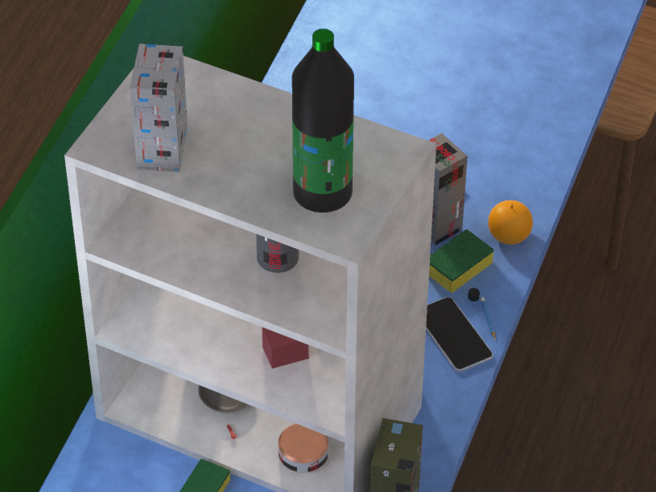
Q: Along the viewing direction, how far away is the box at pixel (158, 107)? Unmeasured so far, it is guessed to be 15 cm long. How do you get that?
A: Real span: about 19.1 cm
Endpoints: (154, 45), (162, 169)
Span in the image = sqrt((162 - 154)^2 + (169 - 45)^2) = 124 px
Focal length: about 2260 px
Distance = focal length * real span / span in the image = 2260 * 19.1 / 124 = 348.1 cm
